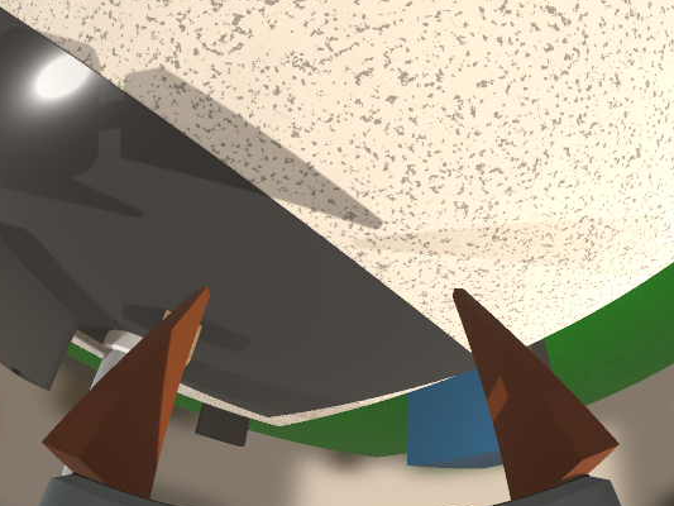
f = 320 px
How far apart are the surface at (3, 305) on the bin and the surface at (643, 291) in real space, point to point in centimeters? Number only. 238.5
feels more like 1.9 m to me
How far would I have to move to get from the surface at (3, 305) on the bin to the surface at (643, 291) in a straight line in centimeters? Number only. 238.5
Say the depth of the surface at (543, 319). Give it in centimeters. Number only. 19.1
